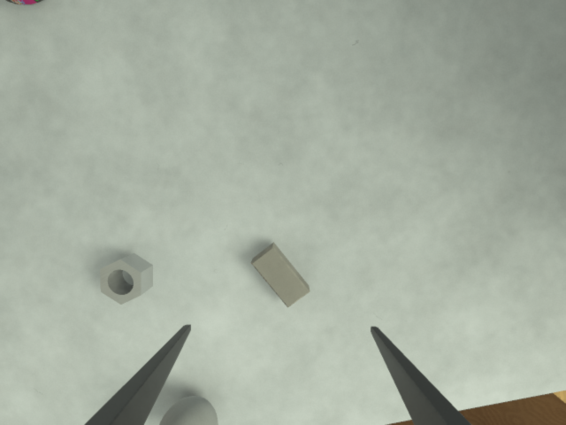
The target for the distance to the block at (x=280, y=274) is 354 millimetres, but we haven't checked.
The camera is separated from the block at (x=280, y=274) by 225 millimetres.
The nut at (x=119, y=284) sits 240 millimetres from the camera.
